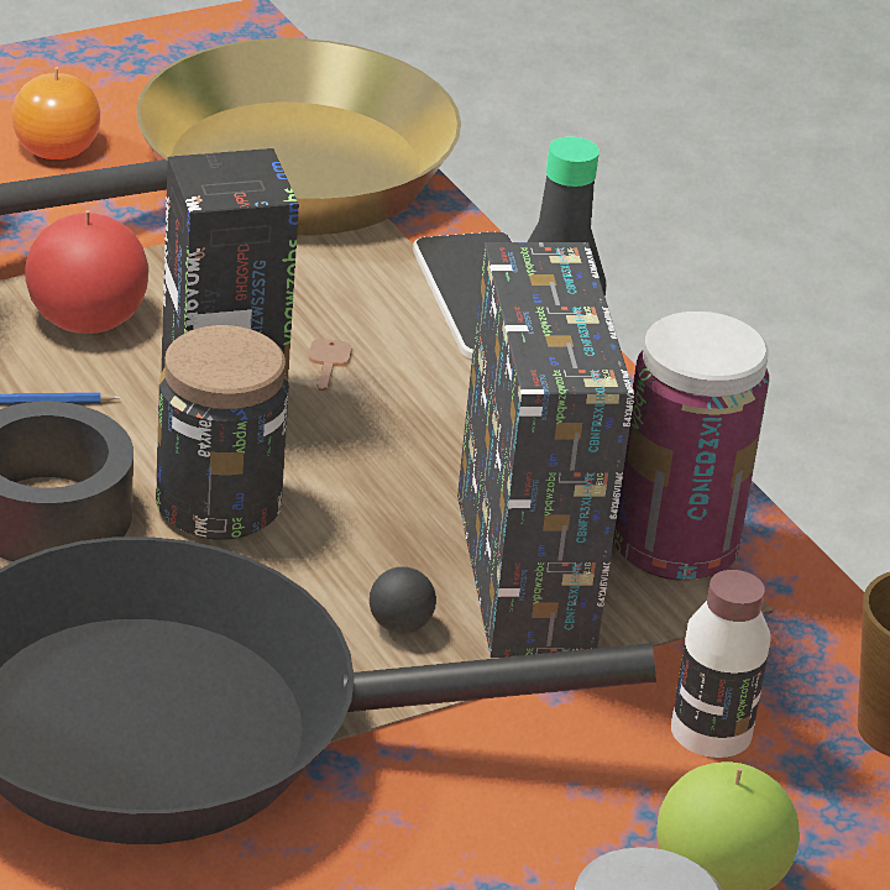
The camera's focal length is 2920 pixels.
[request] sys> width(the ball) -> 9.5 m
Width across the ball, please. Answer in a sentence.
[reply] 9.5 m can't be right. It looks like about 0.04 m.
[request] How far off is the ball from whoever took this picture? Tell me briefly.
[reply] Estimated at 1.71 m.
